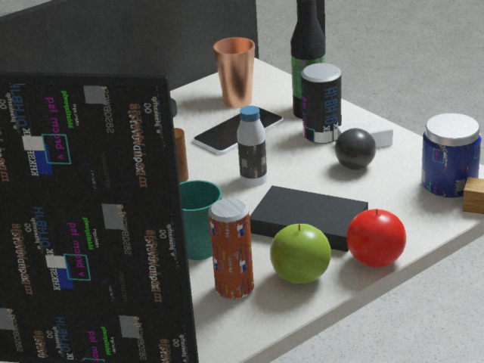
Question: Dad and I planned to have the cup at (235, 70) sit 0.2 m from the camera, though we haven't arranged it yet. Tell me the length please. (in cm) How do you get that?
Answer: Depth: about 185.3 cm
Edges: (234, 37), (234, 107)
Apparent size = 107 - 37 = 70 px
Focal length: about 1030 px
Real size = depth * apparent size / focal length = 185.3 * 70 / 1030 = 12.6 cm
